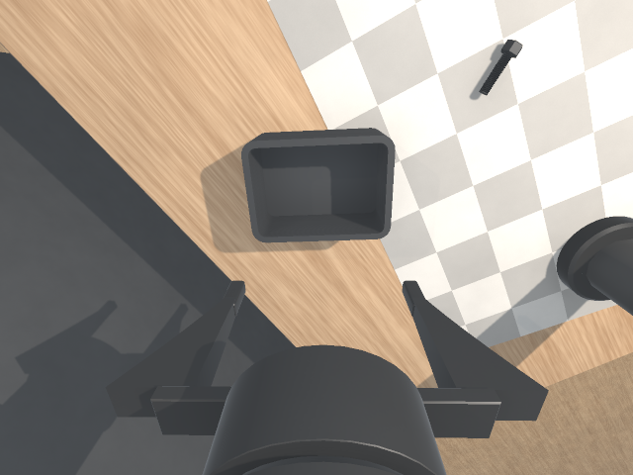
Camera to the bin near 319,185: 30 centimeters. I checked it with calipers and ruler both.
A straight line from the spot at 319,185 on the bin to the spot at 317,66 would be 10 centimeters long.
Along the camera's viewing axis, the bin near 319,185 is 30 centimeters out.
